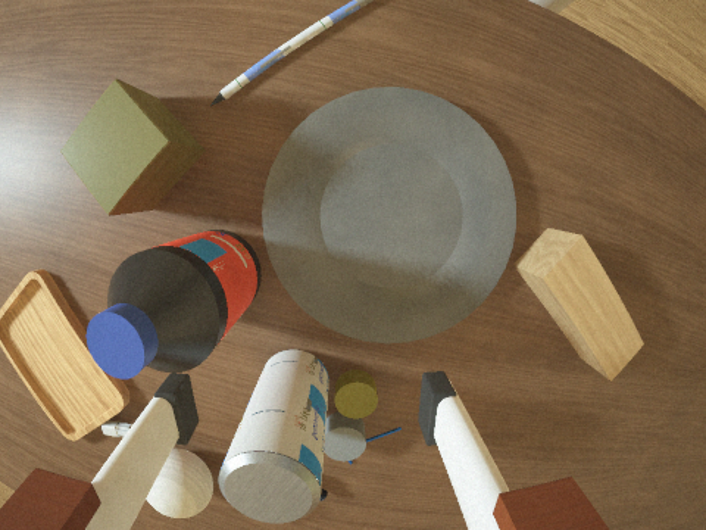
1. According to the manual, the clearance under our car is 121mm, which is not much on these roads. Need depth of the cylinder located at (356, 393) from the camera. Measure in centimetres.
27.4 centimetres.
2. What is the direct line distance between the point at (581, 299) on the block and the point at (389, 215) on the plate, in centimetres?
15.3 centimetres.
